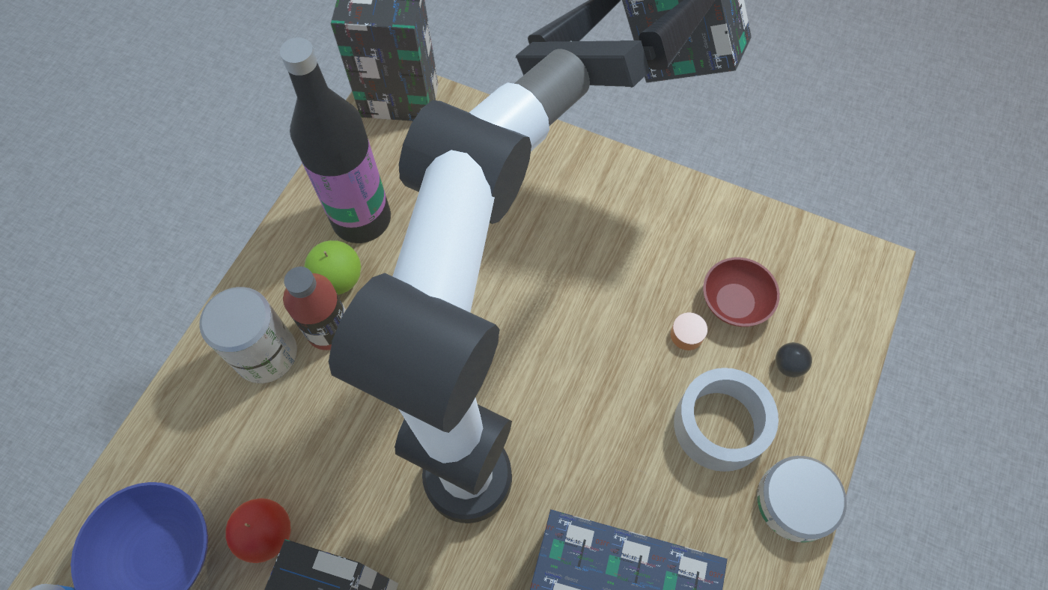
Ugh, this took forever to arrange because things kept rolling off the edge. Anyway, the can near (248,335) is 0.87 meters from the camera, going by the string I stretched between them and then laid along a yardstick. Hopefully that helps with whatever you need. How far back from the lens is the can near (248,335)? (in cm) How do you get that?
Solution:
Distance from the camera = 87.0 cm, as given
There's nothing to calculate: the depth is 87.0 cm.
